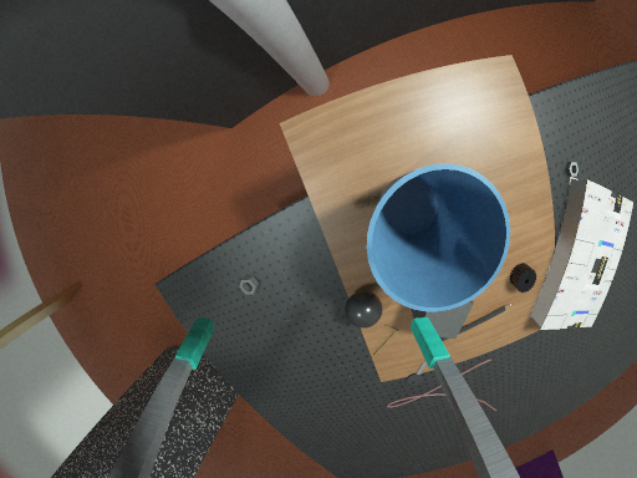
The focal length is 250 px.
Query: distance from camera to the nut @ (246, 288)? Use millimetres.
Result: Around 291 mm
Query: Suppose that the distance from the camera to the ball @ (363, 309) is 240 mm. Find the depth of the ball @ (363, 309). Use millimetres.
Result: 240 mm
